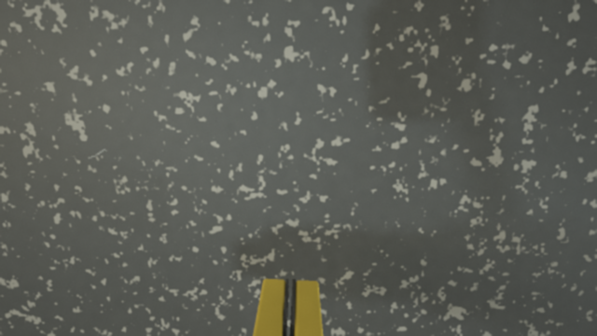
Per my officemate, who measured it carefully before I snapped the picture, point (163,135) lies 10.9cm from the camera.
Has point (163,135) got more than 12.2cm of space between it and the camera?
no
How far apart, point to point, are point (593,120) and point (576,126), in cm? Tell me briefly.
Straight line: 0.5cm.
